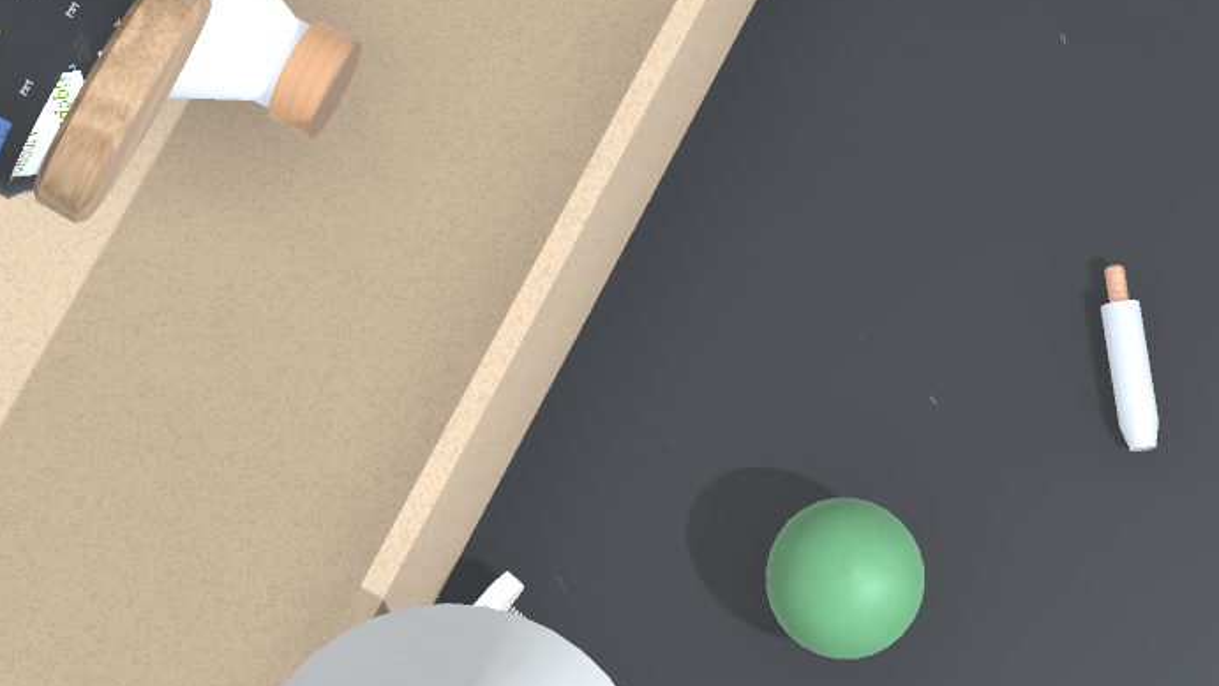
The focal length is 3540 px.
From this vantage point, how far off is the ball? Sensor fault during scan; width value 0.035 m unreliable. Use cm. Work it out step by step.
Real size ≈ 4.2 cm
Opposite edges: (788, 521), (900, 634)
Size in the image = √((900 - 788)² + (634 - 521)²) = 159 px
Distance = focal length × real size / size in the image = 3540 × 4.2 / 159 = 93.5 cm
